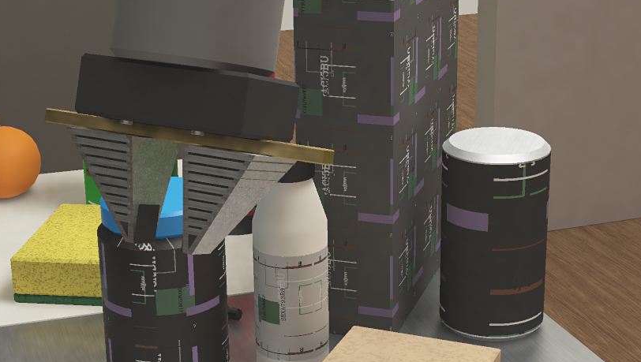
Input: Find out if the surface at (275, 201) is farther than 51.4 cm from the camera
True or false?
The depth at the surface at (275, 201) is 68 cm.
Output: True
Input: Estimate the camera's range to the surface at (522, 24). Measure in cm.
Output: 290.5 cm.
